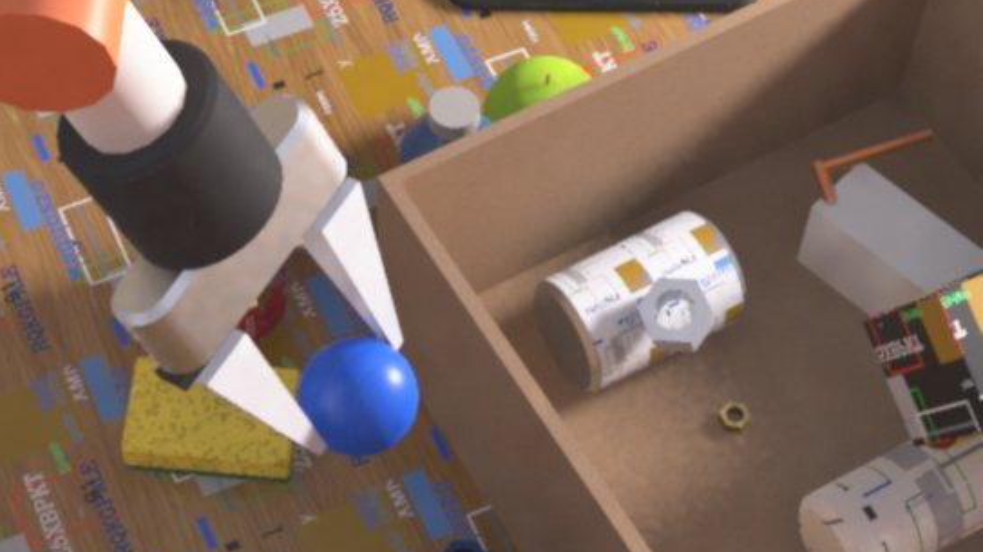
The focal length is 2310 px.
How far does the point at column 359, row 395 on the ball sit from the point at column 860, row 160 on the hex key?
approx 0.481m
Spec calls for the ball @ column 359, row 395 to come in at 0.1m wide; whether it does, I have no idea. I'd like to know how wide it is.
About 0.052m.
